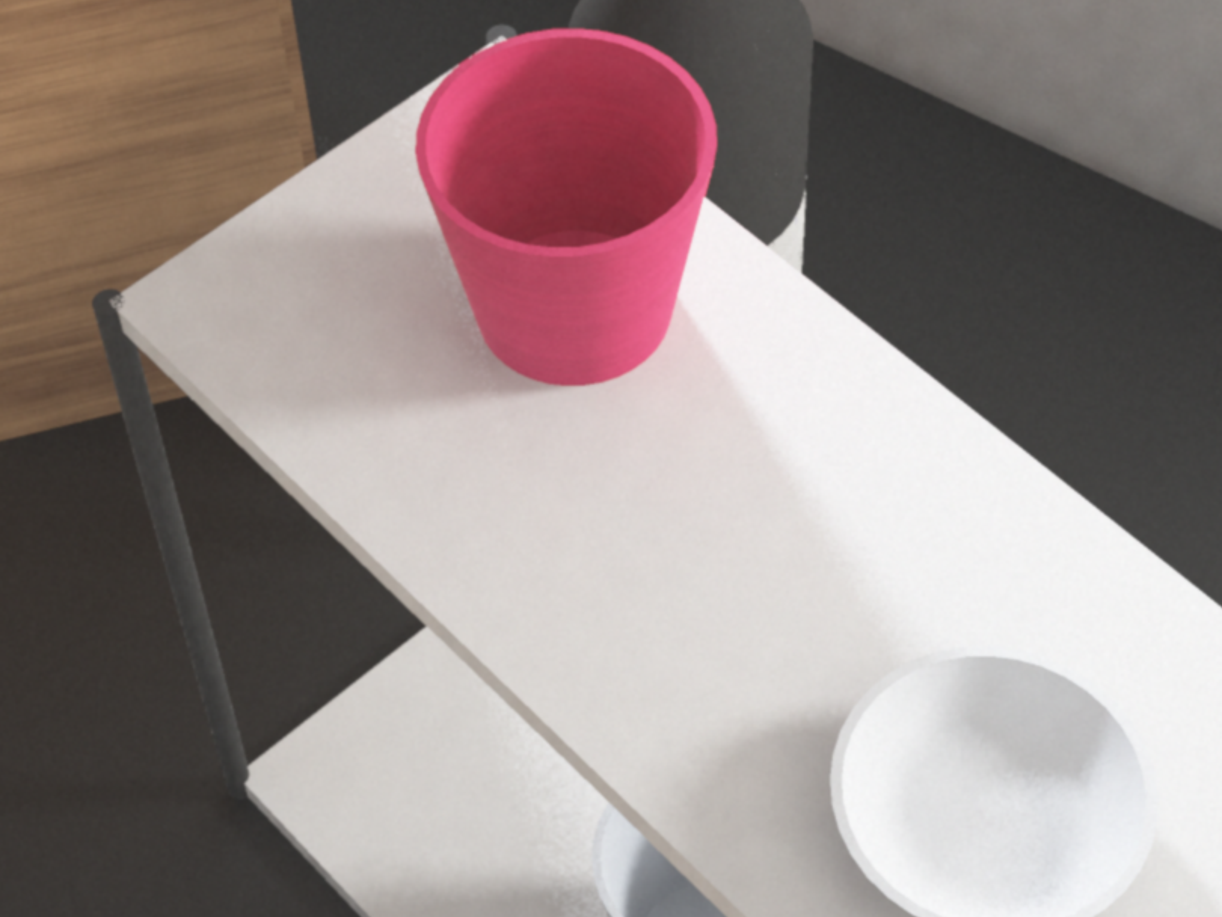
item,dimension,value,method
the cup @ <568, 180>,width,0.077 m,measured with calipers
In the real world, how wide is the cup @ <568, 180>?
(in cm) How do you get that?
Real size ≈ 7.7 cm (from the question)
Answer: 7.7 cm
